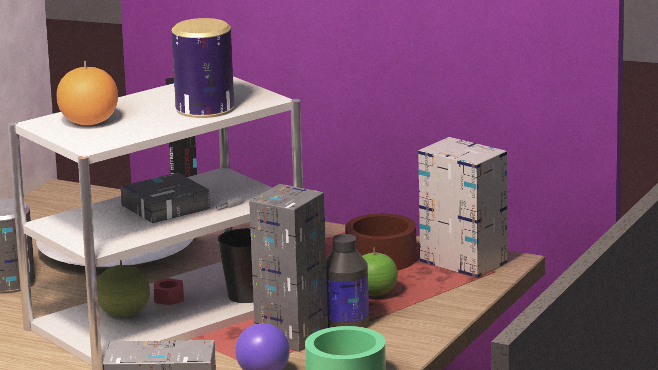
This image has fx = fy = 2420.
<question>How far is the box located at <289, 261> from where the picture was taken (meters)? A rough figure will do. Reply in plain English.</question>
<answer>The box located at <289, 261> sits 3 m from the camera.</answer>
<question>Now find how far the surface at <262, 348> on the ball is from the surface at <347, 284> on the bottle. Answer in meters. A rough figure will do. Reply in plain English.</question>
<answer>The distance from the surface at <347, 284> on the bottle to the surface at <262, 348> on the ball is 0.2 m.</answer>
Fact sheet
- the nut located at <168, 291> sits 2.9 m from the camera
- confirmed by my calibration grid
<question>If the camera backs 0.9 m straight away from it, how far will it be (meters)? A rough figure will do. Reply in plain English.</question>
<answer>Going by the figure you gave, it's 3.8 m.</answer>
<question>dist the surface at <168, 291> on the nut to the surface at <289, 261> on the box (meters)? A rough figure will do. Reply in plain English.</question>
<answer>The distance from the surface at <168, 291> on the nut to the surface at <289, 261> on the box is 0.2 m.</answer>
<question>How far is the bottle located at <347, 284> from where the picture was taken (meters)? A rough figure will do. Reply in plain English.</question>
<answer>Measured from the camera, the bottle located at <347, 284> is 2.8 m away.</answer>
